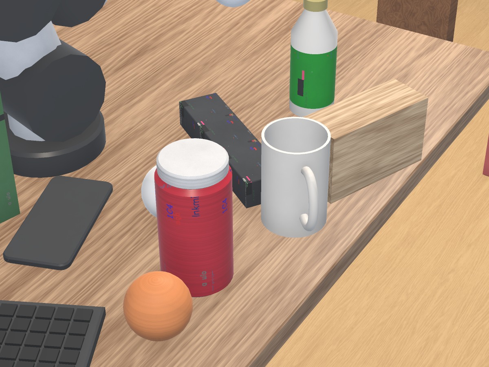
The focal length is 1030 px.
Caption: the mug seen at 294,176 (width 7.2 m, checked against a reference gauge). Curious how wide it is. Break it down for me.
7.2 m can't be right, so I'll go by the picture.
Distance ≈ 110.2 cm
Endpoints: (261, 177), (328, 177)
Apparent size = 328 - 261 = 67 px
Physical size = distance · apparent size / focal length = 110.2 · 67 / 1030 = 7.2 cm
